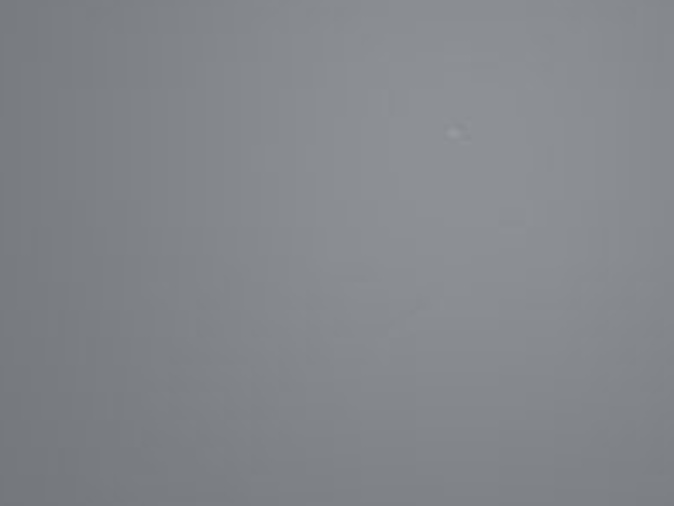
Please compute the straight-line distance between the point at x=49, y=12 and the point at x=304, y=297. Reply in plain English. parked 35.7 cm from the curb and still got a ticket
Approximately 8.3 cm.
